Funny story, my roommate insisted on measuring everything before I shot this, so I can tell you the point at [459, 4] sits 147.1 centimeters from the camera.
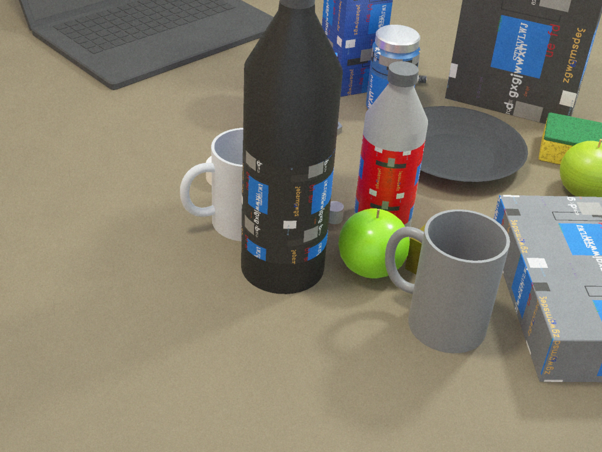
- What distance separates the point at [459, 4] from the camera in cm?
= 147.1
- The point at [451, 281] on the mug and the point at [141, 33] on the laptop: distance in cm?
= 72.1
